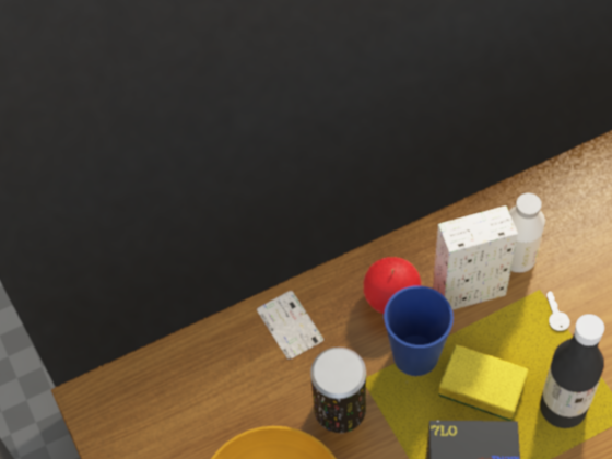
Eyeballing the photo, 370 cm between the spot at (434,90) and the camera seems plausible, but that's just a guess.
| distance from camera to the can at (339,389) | 156 cm. |
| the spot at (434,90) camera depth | 211 cm. |
